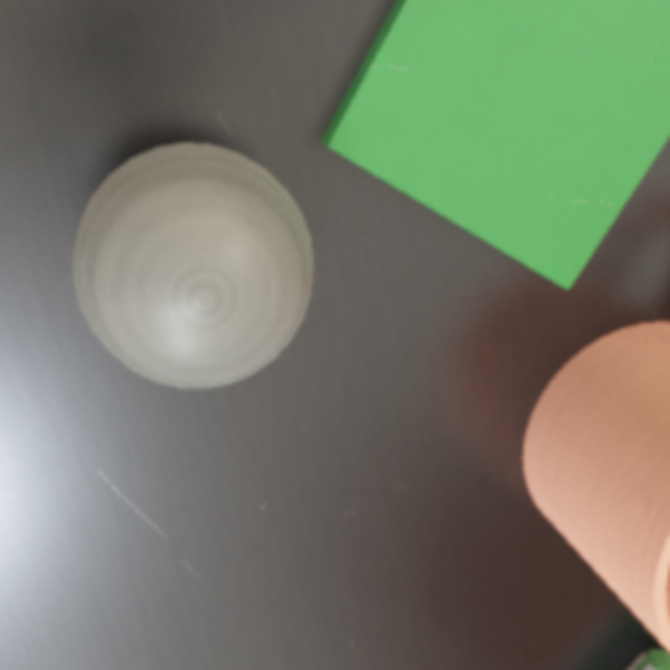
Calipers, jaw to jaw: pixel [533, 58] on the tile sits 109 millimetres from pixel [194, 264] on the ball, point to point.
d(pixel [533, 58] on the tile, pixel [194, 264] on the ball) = 109 millimetres.
